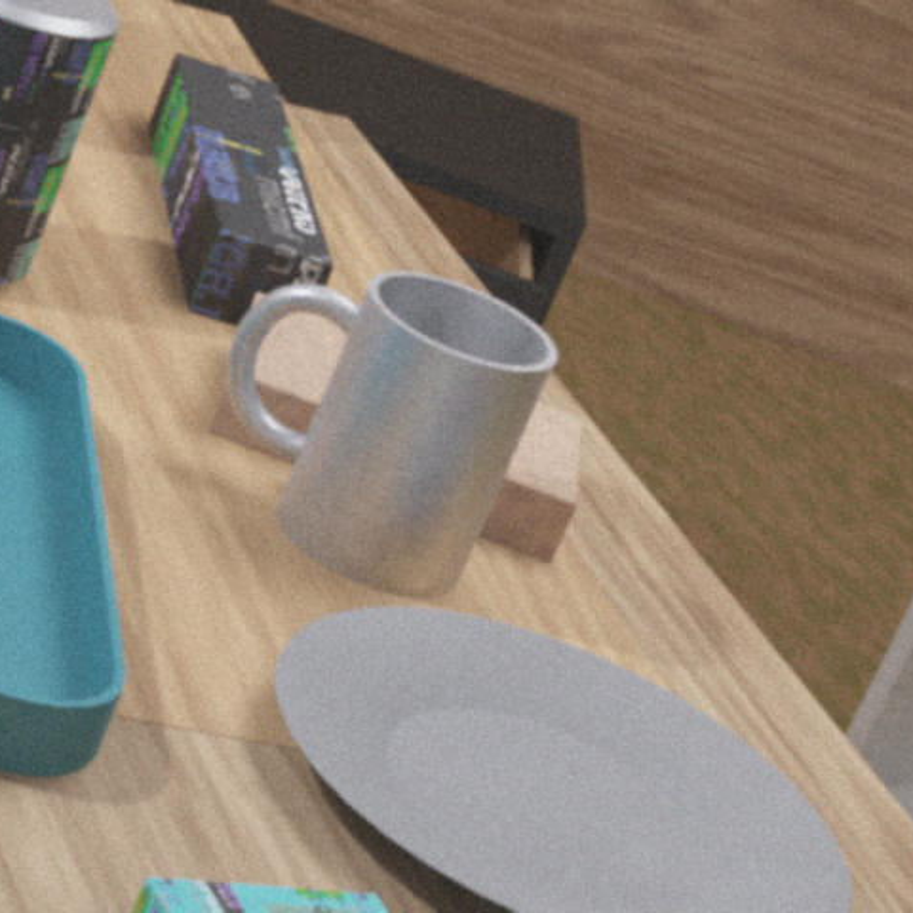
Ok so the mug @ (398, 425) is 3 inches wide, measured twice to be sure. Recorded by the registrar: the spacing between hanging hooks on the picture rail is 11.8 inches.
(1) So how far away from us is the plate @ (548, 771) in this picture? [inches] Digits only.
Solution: 32.8
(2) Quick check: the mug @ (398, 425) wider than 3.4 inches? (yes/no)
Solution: no
